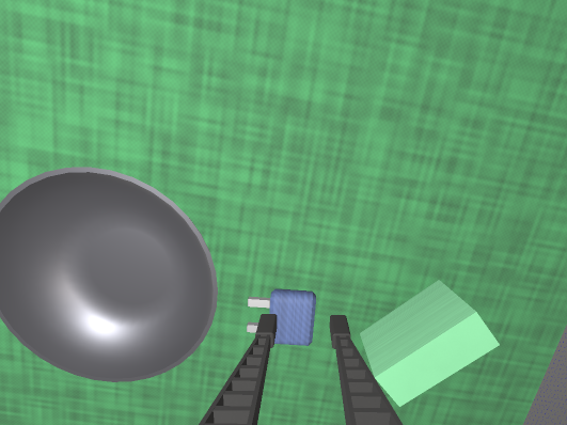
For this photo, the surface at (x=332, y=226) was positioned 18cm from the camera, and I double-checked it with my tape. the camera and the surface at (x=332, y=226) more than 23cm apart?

nope

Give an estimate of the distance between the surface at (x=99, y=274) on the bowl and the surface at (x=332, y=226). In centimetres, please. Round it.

16cm

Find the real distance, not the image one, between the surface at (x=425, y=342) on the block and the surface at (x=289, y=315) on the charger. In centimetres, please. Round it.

8cm

